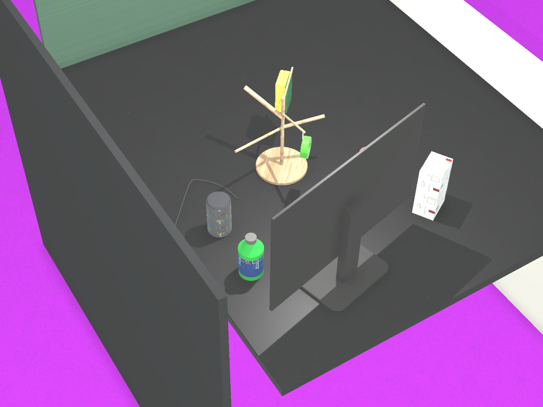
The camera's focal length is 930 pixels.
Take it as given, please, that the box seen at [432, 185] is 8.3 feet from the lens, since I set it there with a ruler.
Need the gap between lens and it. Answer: 8.3 feet.
